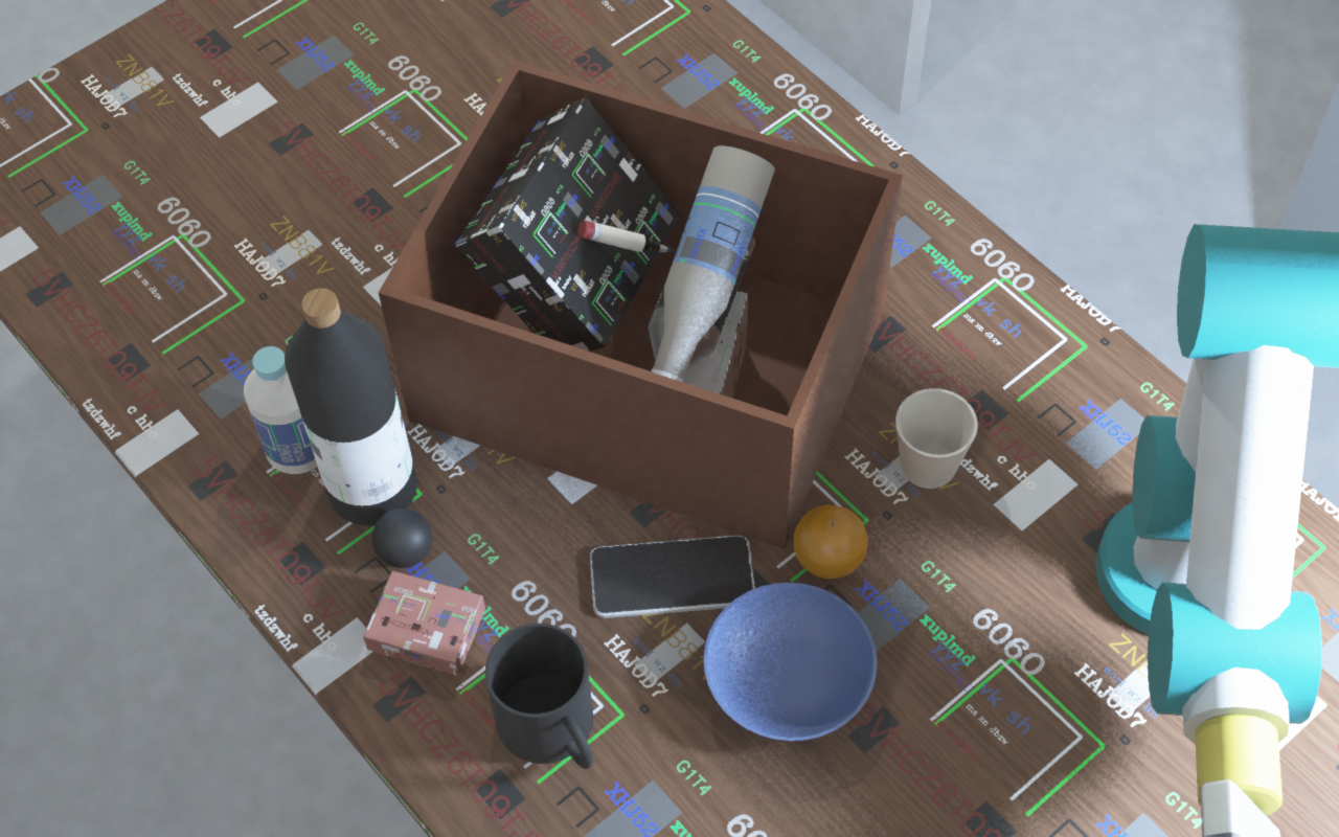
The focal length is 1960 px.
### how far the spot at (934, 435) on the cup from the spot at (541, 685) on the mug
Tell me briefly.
Approximately 0.46 meters.

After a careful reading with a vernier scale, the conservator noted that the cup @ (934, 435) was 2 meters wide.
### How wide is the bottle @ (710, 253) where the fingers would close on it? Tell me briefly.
I'd say 0.06 meters.

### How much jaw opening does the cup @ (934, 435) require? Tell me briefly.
I think there's been a mix-up: it looks like 0.08 meters, not 2 meters.

